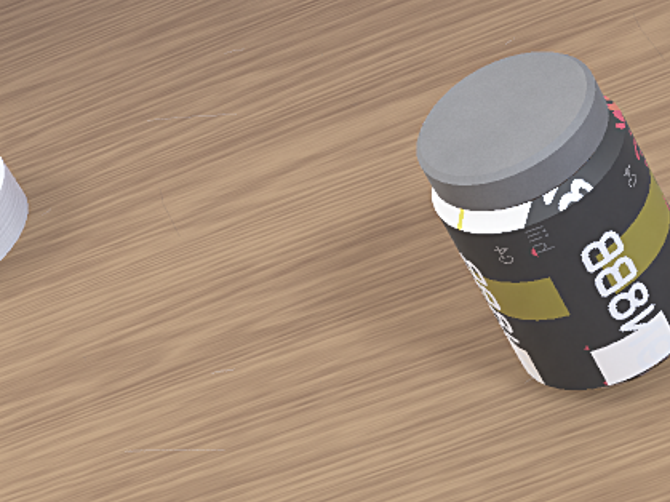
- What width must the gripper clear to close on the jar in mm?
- 64 millimetres
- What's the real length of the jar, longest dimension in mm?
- 110 millimetres
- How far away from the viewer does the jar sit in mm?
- 1156 millimetres
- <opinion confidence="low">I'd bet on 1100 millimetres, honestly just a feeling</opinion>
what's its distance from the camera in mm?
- 1156 millimetres
